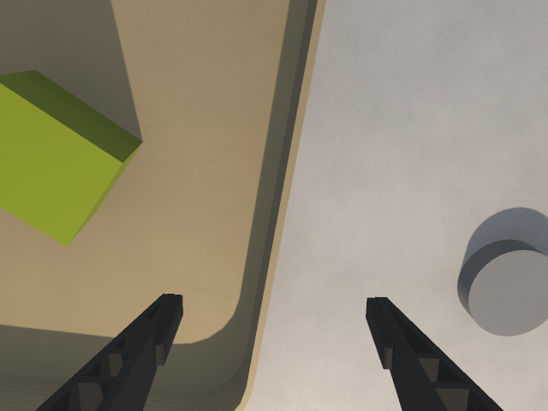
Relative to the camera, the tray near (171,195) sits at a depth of 21.2 centimeters.
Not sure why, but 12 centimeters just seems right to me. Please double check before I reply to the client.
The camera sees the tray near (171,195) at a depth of 21.2 centimeters.
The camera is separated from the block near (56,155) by 16.7 centimeters.
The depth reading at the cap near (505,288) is 22.5 centimeters.
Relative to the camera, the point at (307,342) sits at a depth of 24.1 centimeters.
